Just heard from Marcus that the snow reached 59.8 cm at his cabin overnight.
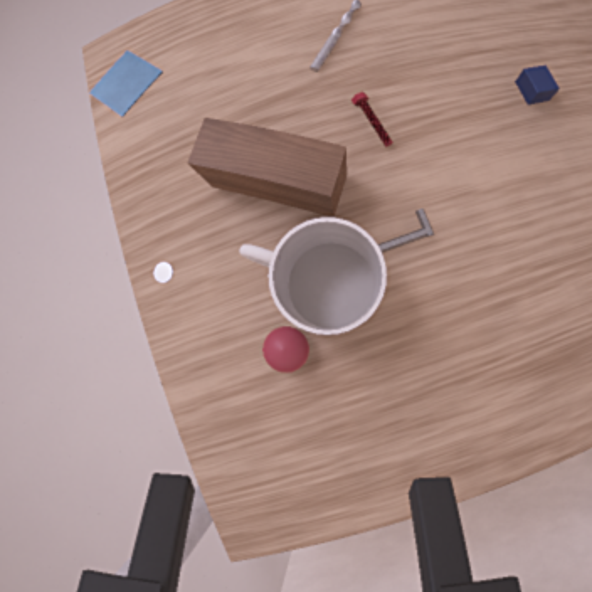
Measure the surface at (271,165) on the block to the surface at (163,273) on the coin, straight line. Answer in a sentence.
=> The distance from the surface at (271,165) on the block to the surface at (163,273) on the coin is 16.4 cm.
